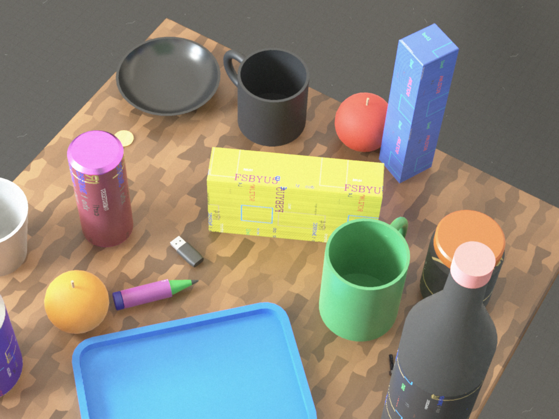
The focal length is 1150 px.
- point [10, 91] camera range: 215 centimeters
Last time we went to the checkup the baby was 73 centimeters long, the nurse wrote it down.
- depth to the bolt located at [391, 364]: 111 centimeters
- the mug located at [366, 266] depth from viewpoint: 116 centimeters
